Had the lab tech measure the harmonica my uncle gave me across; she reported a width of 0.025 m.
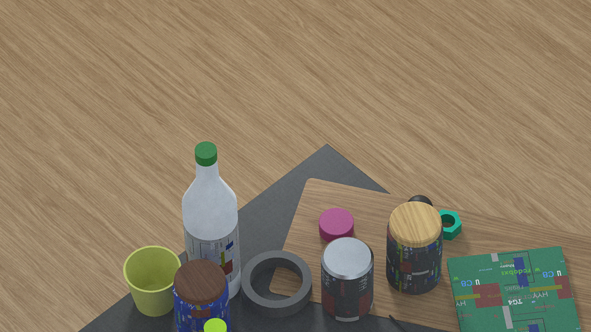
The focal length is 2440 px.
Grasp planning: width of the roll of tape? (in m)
0.1 m, roughly.

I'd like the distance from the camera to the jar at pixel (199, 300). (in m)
Maybe 3.31 m.

